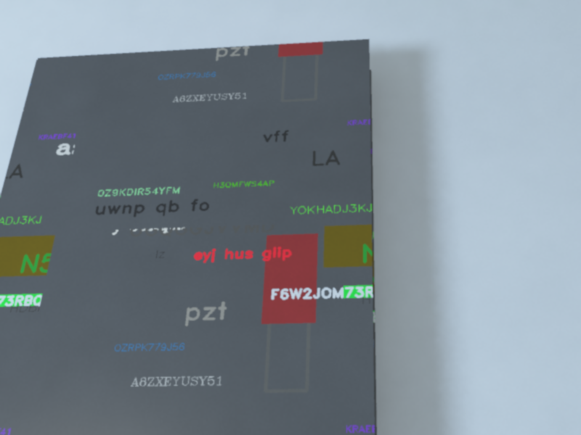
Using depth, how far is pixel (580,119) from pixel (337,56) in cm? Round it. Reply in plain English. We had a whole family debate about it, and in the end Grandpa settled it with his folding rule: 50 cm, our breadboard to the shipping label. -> 10 cm
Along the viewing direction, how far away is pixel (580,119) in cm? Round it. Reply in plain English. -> Around 36 cm.
